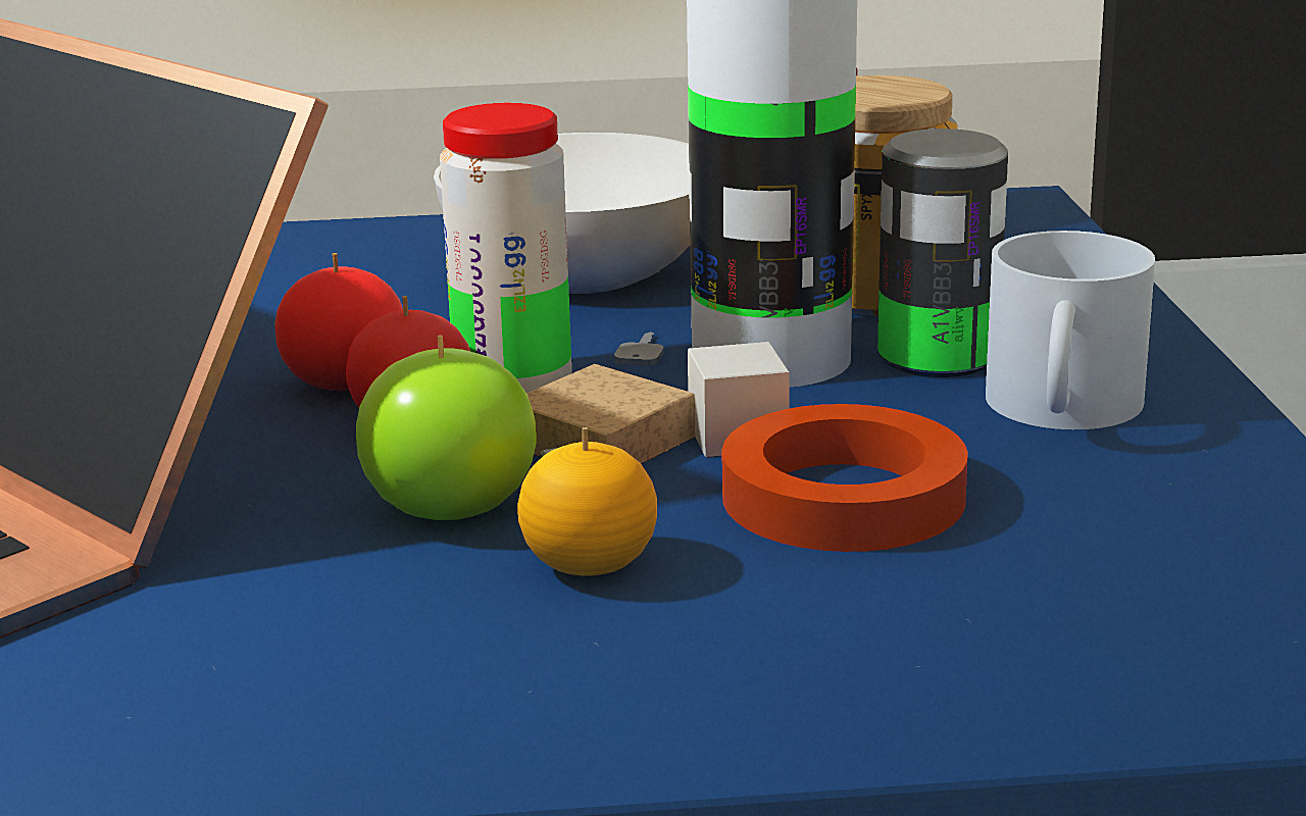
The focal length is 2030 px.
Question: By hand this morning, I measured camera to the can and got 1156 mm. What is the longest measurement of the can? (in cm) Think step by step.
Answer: Depth ≈ 115.6 cm, as given
Edge pixels: (939, 377), (945, 129)
Apparent size = √((945 - 939)² + (377 - 129)²) = 248 px
Physical size = depth × apparent size / focal length = 115.6 × 248 / 2030 = 14.1 cm
